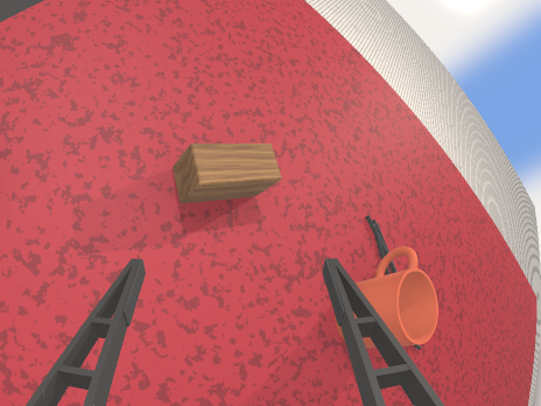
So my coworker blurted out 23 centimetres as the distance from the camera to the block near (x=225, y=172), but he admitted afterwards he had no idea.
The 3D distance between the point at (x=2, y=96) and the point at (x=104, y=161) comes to 11.1 centimetres.
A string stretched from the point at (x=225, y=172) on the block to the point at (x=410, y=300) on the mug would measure 23.8 centimetres.
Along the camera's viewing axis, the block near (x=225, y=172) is 26.1 centimetres out.
